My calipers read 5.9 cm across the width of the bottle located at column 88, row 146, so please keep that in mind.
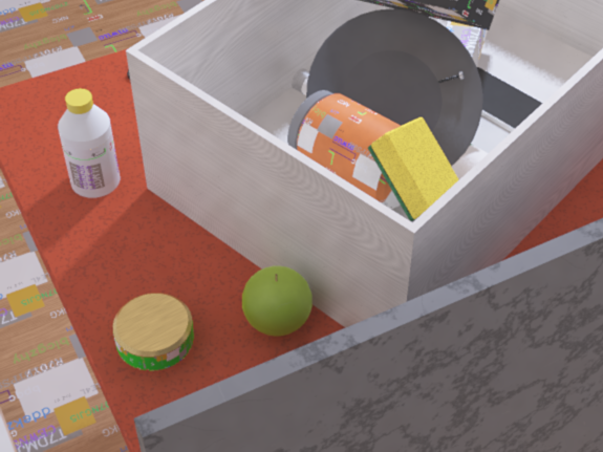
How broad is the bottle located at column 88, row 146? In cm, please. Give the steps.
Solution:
True size ≈ 5.9 cm (given)
There's nothing to calculate: the width is 5.9 cm.
